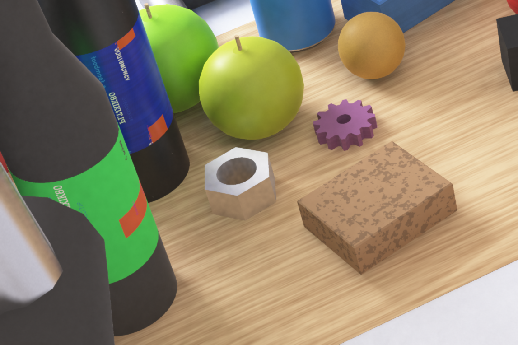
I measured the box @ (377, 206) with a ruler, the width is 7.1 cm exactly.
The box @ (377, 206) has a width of 7.1 cm.
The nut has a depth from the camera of 75.2 cm.
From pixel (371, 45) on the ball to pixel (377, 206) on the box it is 13 cm.
